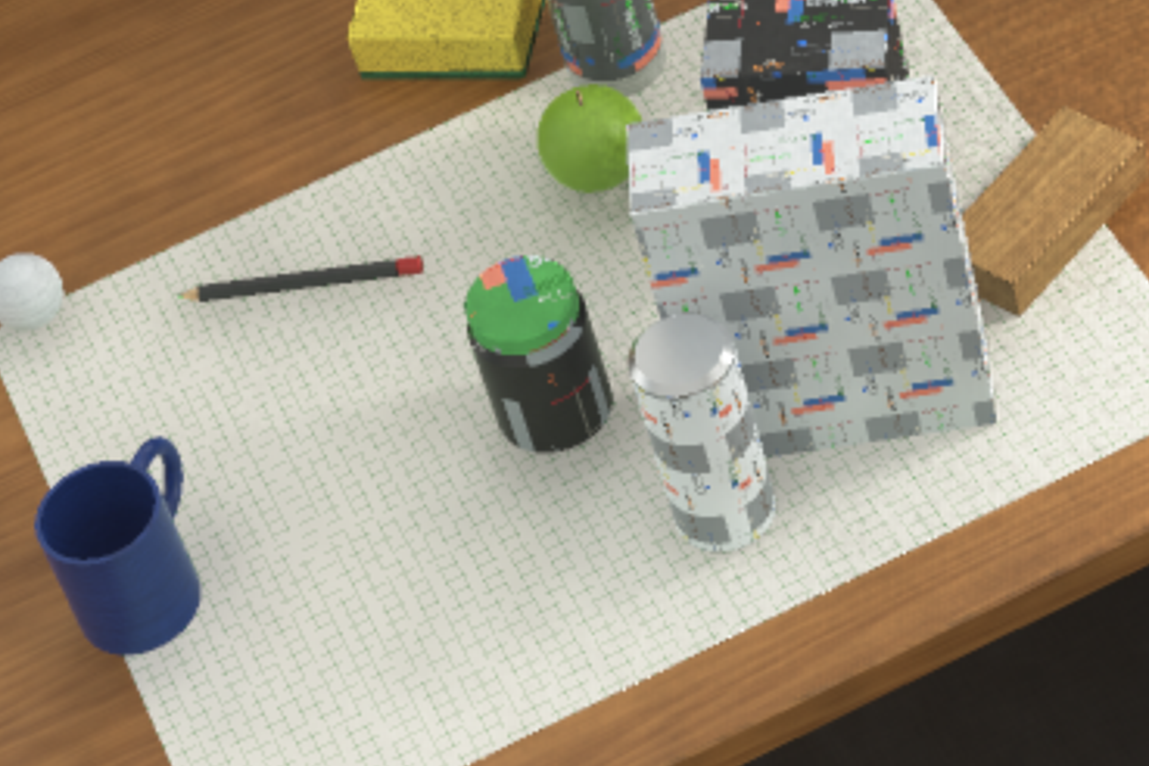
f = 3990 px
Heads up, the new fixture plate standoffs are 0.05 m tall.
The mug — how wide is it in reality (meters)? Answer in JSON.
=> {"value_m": 0.07}
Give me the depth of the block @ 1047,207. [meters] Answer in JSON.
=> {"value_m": 2.11}
